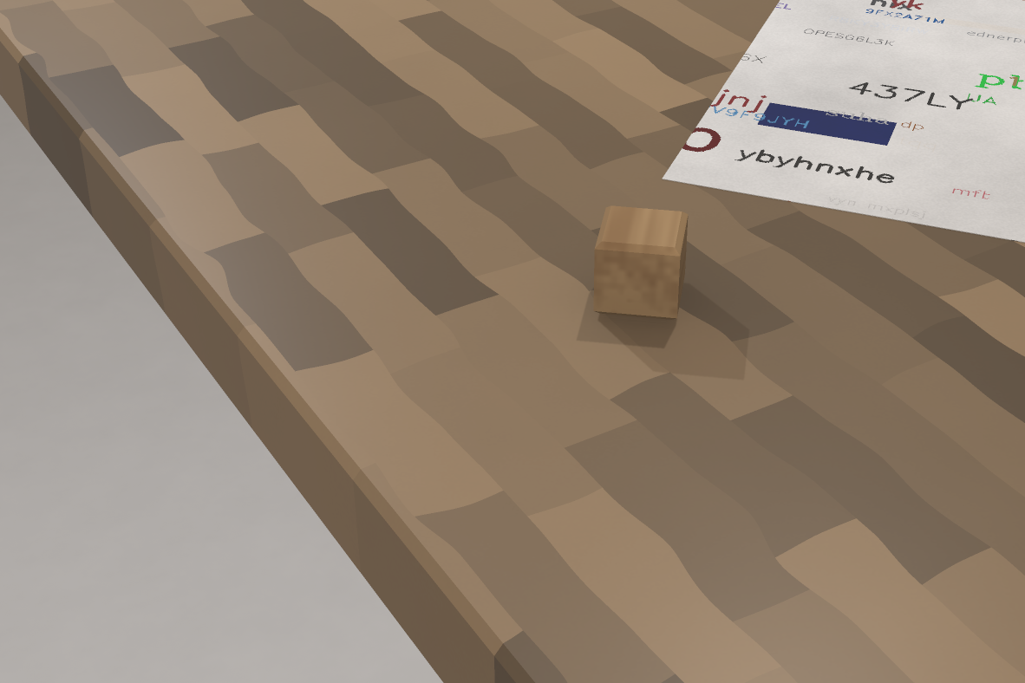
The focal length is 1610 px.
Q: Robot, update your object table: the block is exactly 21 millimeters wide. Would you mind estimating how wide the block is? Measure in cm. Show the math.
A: True size = 2.1 cm (your figure)
So the width is 2.1 cm.
